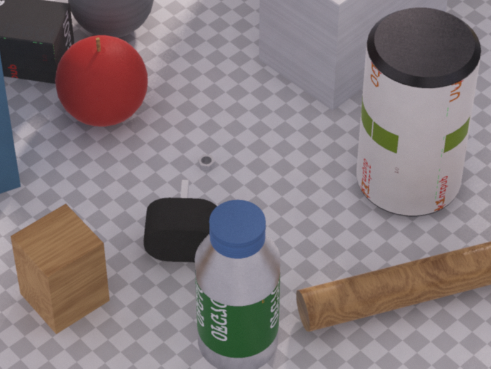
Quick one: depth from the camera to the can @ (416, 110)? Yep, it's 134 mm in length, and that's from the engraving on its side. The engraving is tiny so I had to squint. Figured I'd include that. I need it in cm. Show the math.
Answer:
Physical size ≈ 13.4 cm (your figure)
Edge pixels: (403, 215), (428, 8)
Apparent size = √((428 − 403)² + (215 − 8)²) = 209 px
Focal length ≈ 1550 px
Depth = focal length × physical size ÷ apparent size = 1550 × 13.4 ÷ 209 = 99.4 cm
